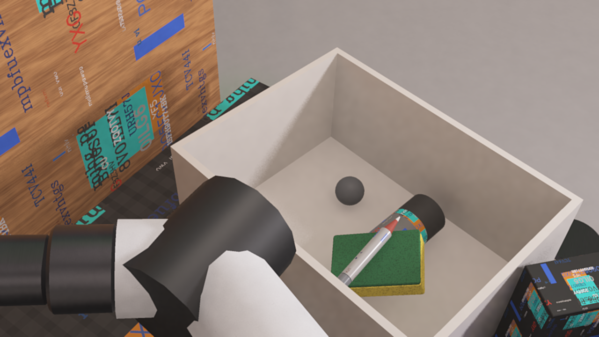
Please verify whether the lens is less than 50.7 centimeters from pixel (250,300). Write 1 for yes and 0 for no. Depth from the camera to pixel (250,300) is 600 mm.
0
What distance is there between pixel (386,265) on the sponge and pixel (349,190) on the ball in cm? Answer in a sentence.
In the real scene, pixel (386,265) on the sponge and pixel (349,190) on the ball are separated by 23.2 centimeters, point to point.
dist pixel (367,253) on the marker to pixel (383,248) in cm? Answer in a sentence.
The direct distance between pixel (367,253) on the marker and pixel (383,248) works out to 4.1 centimeters.
